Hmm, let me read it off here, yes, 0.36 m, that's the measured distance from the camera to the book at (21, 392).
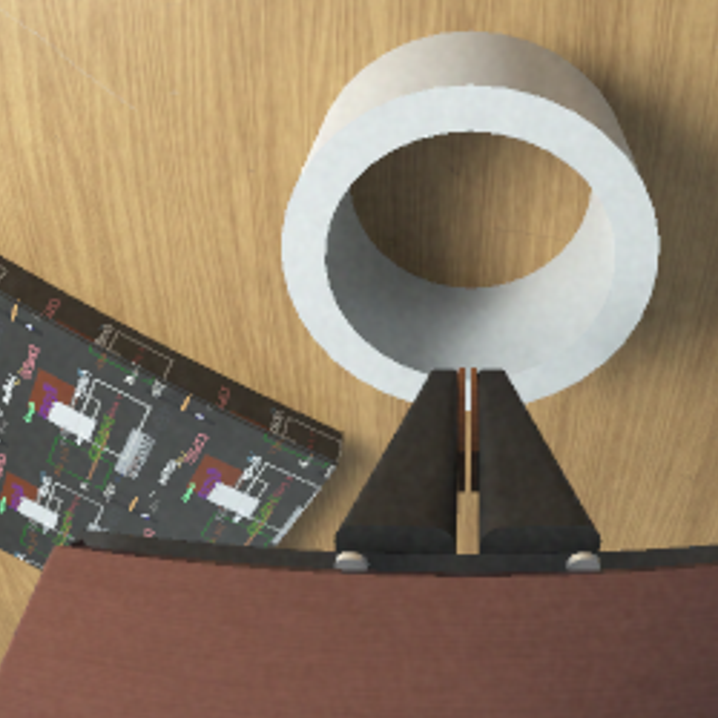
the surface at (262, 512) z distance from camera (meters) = 0.39
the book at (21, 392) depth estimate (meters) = 0.36
